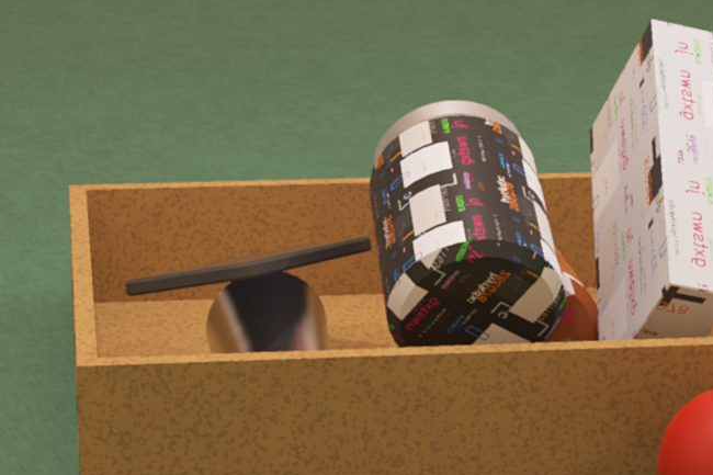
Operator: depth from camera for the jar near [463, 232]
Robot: roughly 1.045 meters
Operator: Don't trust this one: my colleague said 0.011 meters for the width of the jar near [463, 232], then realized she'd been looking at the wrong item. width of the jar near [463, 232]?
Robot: roughly 0.087 meters
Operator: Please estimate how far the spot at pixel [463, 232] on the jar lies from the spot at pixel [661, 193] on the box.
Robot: roughly 0.115 meters
